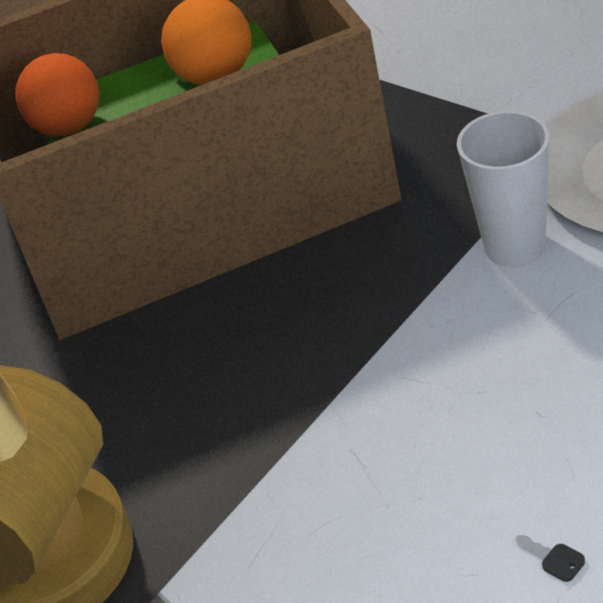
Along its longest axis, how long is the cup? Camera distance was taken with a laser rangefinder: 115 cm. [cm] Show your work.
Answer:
Depth ≈ 115.0 cm (as stated)
Endpoints: (503, 111), (503, 265)
Apparent span = 265 - 111 = 154 px
Focal length ≈ 1520 px
Actual span = depth · apparent span / focal length = 115.0 · 154 / 1520 = 11.7 cm
